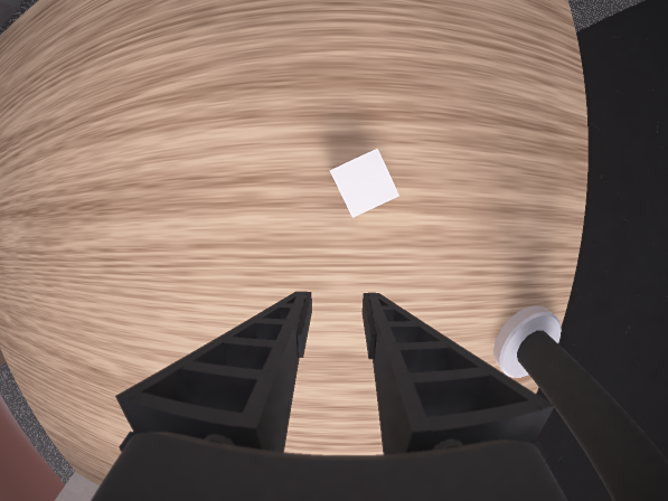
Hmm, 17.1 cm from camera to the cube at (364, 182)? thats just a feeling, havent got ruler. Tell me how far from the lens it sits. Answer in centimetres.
~21 cm

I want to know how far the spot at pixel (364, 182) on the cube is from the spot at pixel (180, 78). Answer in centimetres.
~20.8 cm

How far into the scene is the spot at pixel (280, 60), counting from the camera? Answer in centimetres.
~22 cm

